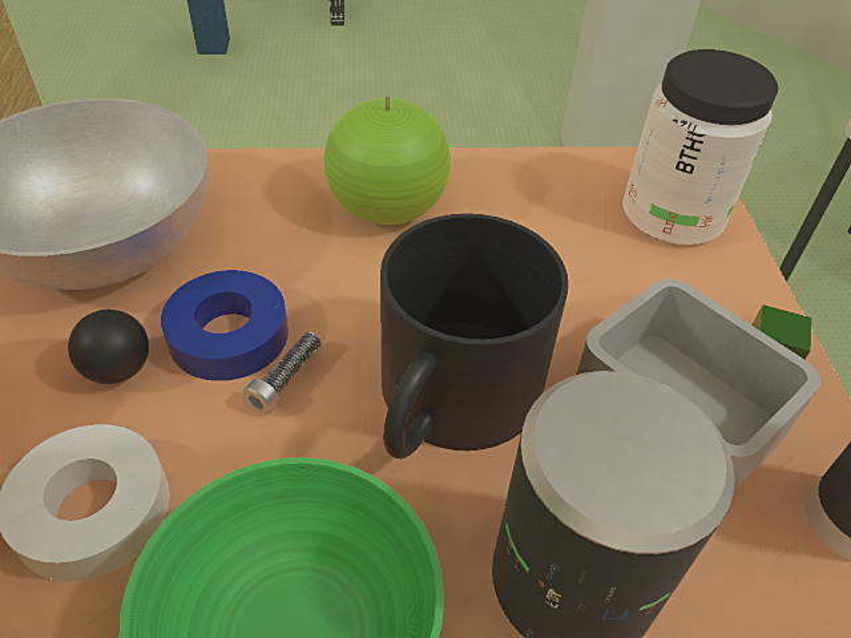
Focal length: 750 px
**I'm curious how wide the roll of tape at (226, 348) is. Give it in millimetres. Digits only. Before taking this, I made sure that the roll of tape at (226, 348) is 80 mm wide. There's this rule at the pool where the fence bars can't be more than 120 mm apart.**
80

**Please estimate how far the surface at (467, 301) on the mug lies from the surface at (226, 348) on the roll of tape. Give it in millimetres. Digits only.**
168

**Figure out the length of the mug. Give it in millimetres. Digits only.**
149

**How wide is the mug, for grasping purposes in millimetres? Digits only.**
103

